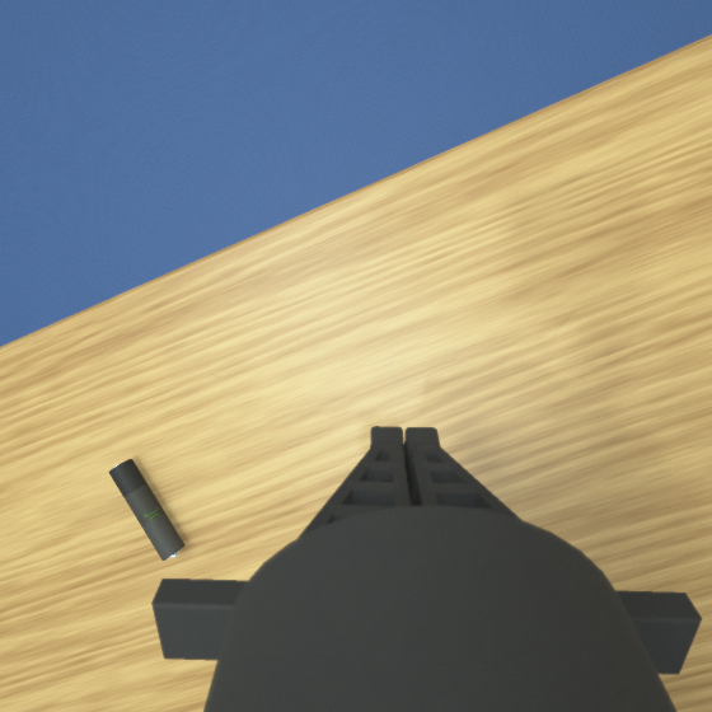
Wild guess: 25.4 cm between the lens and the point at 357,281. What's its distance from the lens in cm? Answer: about 21.2 cm
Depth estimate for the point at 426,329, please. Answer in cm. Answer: about 20.9 cm
